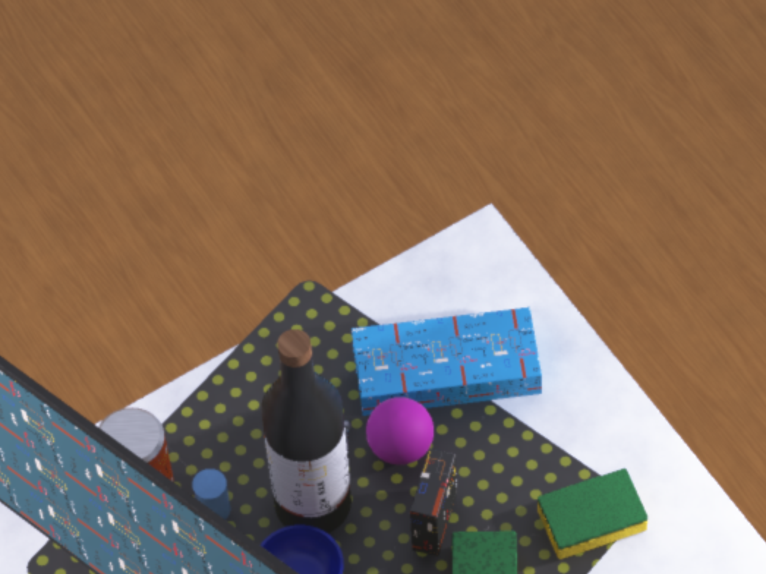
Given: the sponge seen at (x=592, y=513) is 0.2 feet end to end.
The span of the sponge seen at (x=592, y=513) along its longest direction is 0.2 feet.
